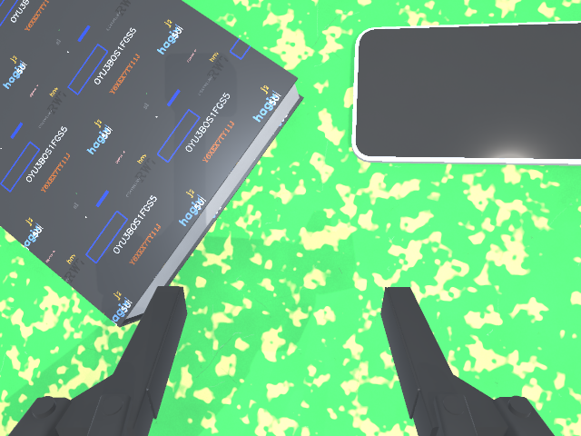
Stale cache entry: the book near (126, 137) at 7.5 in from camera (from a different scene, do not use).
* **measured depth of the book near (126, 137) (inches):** 8.5
